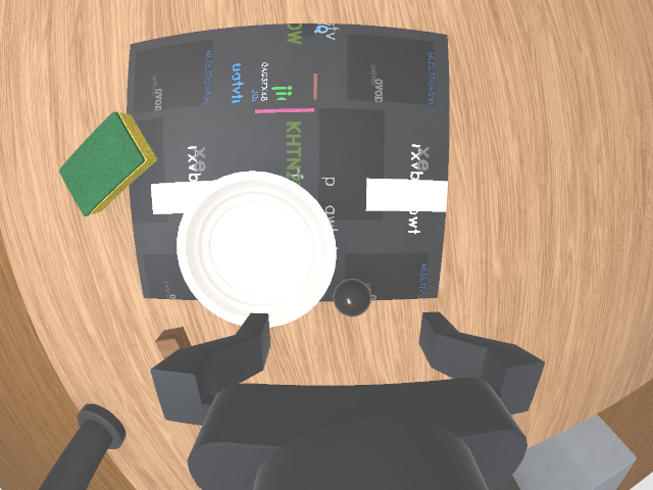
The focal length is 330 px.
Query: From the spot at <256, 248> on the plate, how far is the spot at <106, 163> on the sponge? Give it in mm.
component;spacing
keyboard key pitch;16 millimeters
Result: 184 millimeters.
